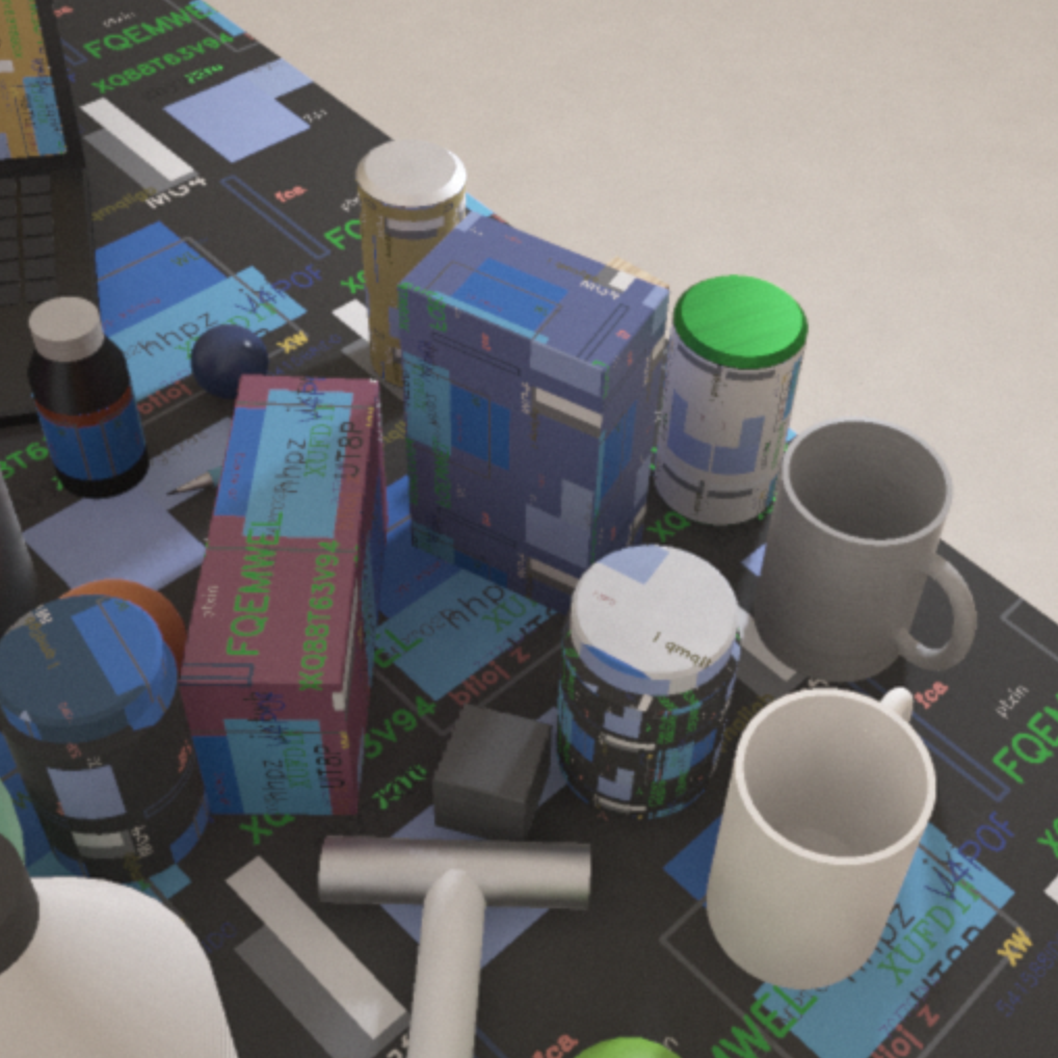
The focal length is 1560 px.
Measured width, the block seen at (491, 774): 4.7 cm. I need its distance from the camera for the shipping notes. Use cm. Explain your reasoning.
Physical size ≈ 4.7 cm (given)
Edges: (439, 762), (544, 788)
Size in the image = √((544 − 439)² + (788 − 762)²) = 108 px
Depth = focal length × physical size ÷ size in the image = 1560 × 4.7 ÷ 108 = 67.9 cm
